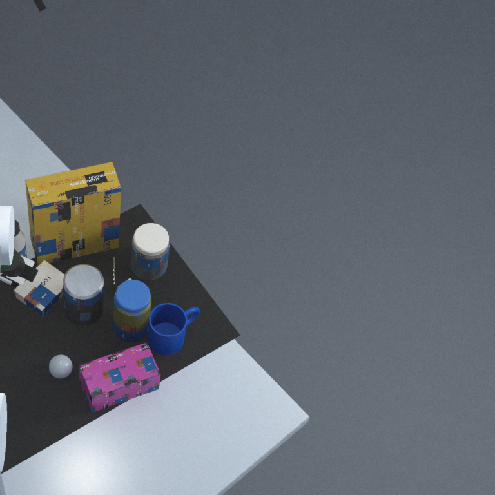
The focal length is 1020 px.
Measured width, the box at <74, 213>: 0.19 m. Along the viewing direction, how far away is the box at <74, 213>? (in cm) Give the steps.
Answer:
True span = 19.0 cm, as given
Edge pixels: (29, 223), (120, 204)
Apparent span = √((120 - 29)² + (223 - 204)²) = 93 px
Depth = focal length × true span / apparent span = 1020 × 19.0 / 93 = 208.4 cm
